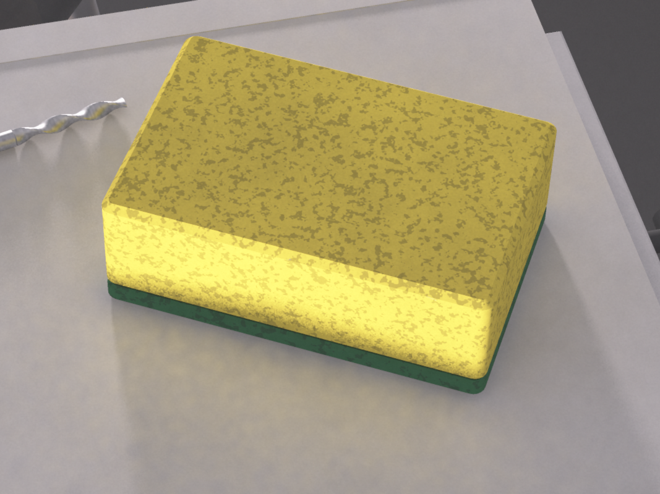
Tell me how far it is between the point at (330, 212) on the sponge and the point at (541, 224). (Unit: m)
0.077 m
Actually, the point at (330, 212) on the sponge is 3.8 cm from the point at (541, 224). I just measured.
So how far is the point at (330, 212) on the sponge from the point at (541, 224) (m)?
0.038 m
